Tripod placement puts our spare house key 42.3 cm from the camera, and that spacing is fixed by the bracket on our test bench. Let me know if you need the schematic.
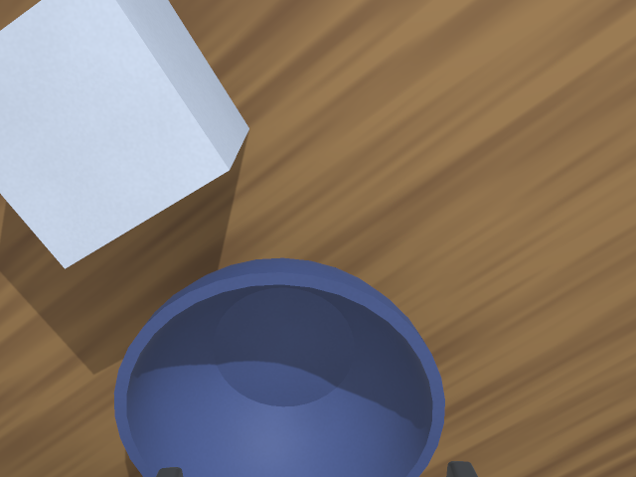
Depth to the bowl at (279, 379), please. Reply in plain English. The z-distance from the camera to the bowl at (279, 379) is 16.1 cm.
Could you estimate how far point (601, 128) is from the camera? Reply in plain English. The distance between the lens and point (601, 128) is 13.8 cm.
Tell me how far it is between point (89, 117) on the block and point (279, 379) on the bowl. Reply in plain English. The direct distance between point (89, 117) on the block and point (279, 379) on the bowl works out to 9.8 cm.
